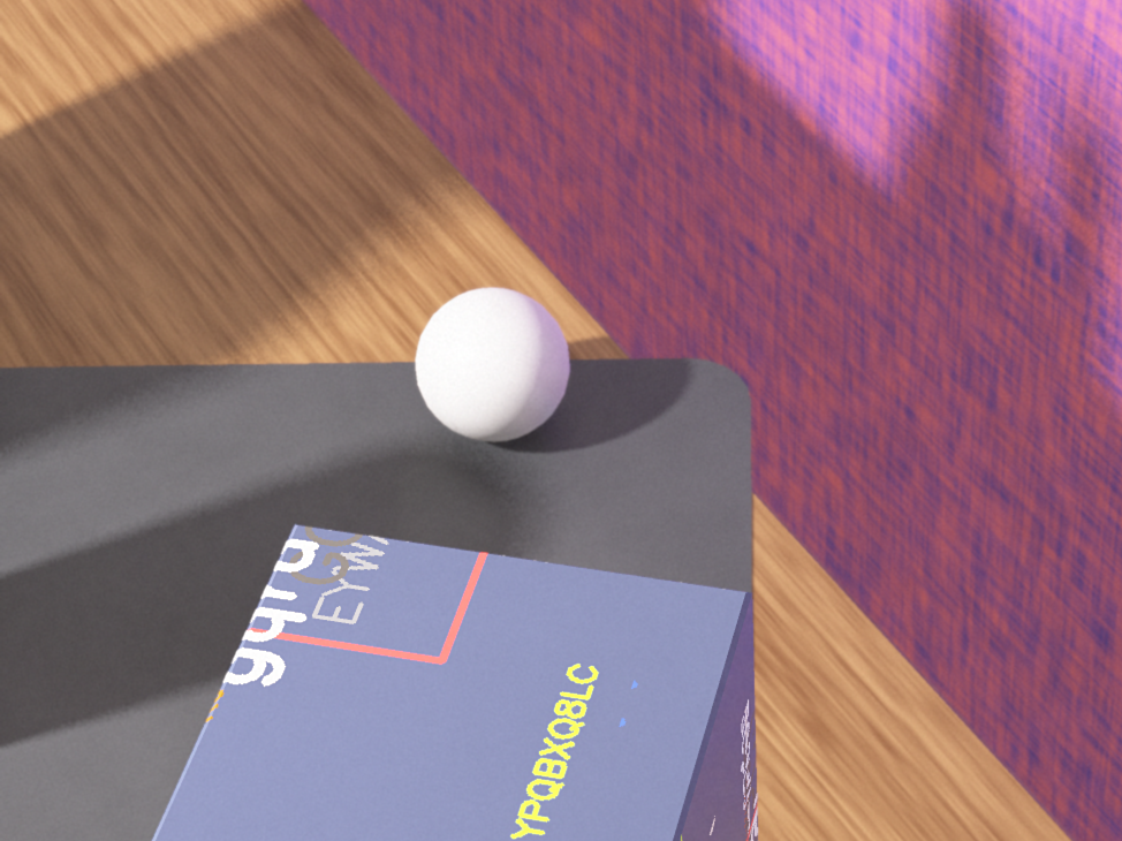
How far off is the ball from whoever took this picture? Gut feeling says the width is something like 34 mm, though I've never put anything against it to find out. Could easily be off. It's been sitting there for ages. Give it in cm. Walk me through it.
Physical size ≈ 3.9 cm
Edge pixels: (439, 310), (546, 418)
Size in the image = √((546 − 439)² + (418 − 310)²) = 152 px
Focal length ≈ 3000 px
Distance from the camera = focal length × physical size ÷ size in the image = 3000 × 3.9 ÷ 152 = 77.0 cm
